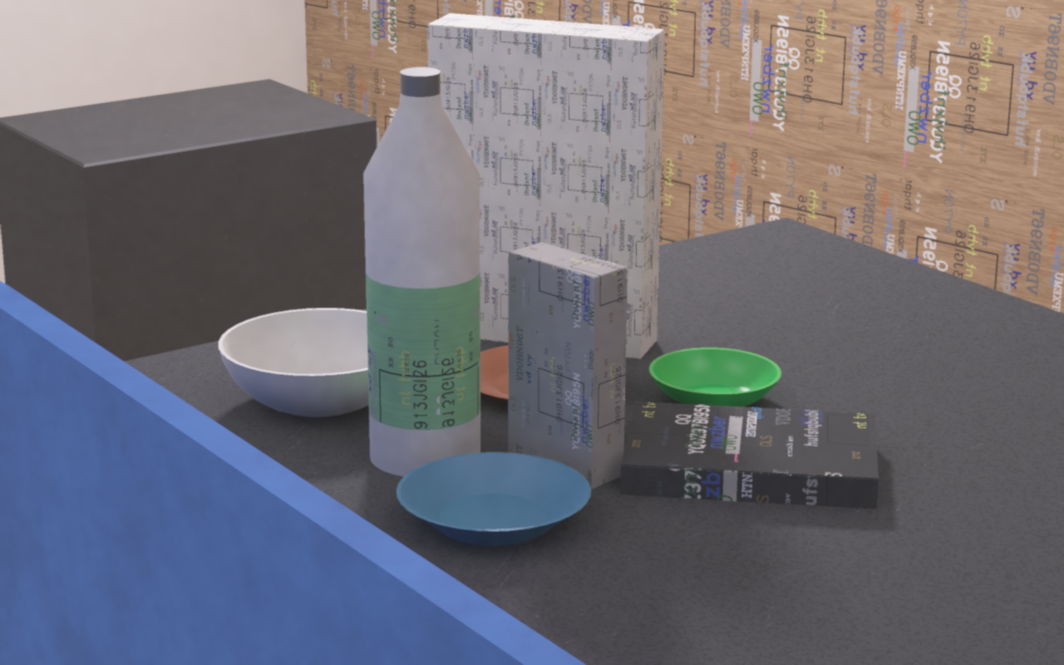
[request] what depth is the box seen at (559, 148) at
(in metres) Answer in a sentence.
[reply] Relative to the camera, the box seen at (559, 148) sits at a depth of 1.86 m.
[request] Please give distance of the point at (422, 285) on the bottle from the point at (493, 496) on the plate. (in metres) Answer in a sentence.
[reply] The segment joining the point at (422, 285) on the bottle and the point at (493, 496) on the plate has a length of 0.17 m.
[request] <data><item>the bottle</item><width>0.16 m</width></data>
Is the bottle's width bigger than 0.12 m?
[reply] yep
